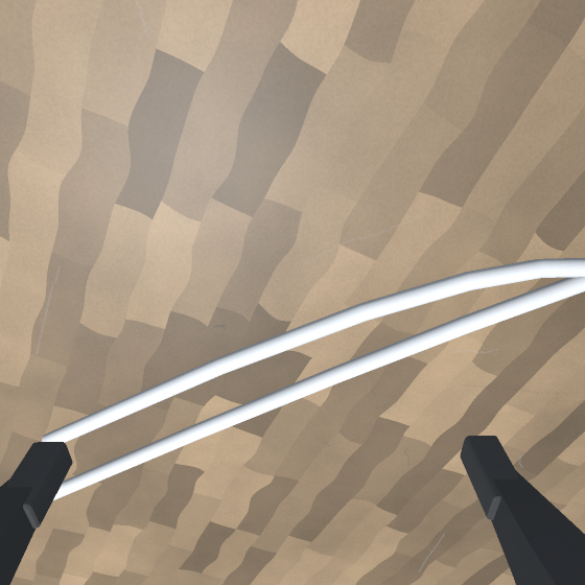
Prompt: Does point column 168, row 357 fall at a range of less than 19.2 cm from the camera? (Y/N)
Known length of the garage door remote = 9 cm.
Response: Y

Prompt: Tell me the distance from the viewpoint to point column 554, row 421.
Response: It's 18 cm away.

